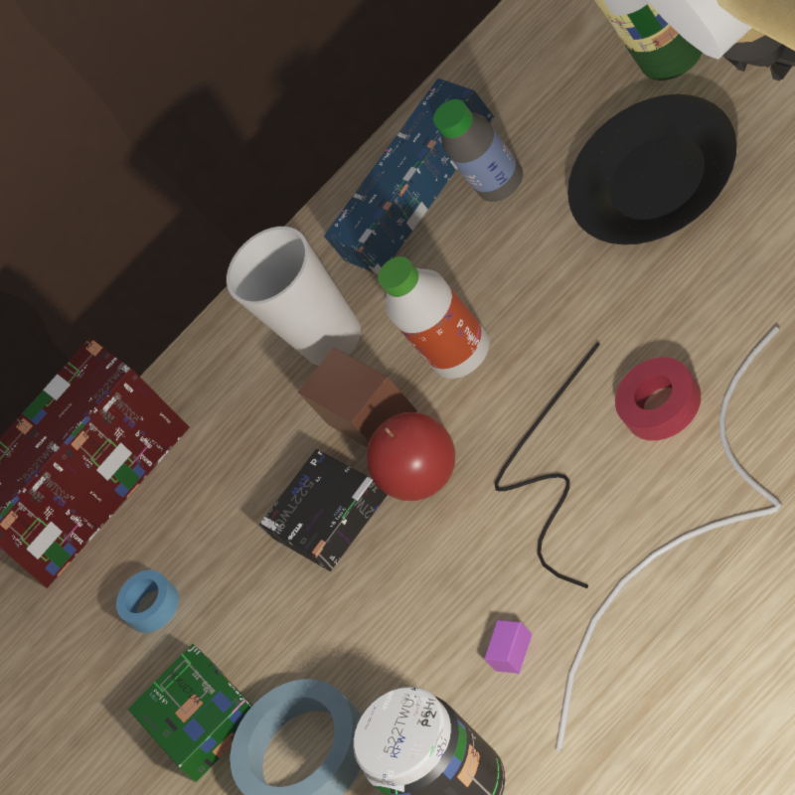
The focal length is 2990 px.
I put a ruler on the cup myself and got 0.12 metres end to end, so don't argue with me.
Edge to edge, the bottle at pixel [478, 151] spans 0.04 metres.
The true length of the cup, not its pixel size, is 0.12 metres.
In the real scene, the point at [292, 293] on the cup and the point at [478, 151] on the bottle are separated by 0.21 metres, point to point.
